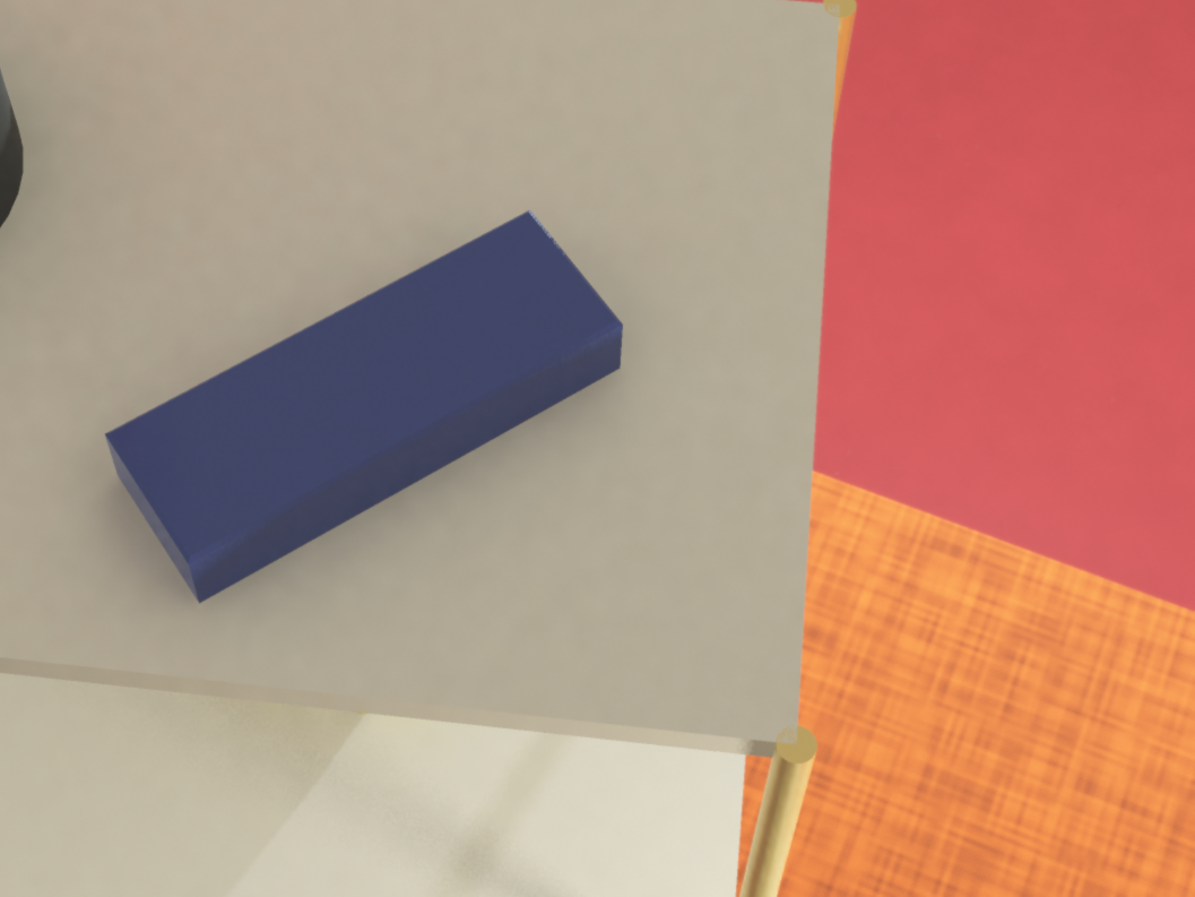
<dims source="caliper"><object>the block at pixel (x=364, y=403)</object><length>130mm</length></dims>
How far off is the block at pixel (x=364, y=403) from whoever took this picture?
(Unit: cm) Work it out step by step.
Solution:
Physical size = 13.0 cm (from the question)
Opposite edges: (147, 521), (583, 277)
Size in pixels = √((583 - 147)² + (521 - 277)²) = 500 px
Focal length ≈ 2240 px
Depth = focal length · physical size / size in pixels = 2240 · 13.0 / 500 = 58.2 cm
